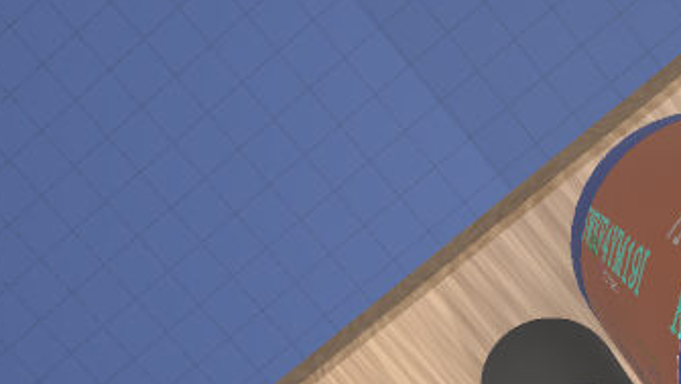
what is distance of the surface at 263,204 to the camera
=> Depth: 85.9 cm.
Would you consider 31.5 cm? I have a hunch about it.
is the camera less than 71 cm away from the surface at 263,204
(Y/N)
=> N.
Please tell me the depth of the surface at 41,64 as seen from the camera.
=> I'd estimate 86.5 cm.
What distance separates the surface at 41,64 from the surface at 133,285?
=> roughly 22.5 cm
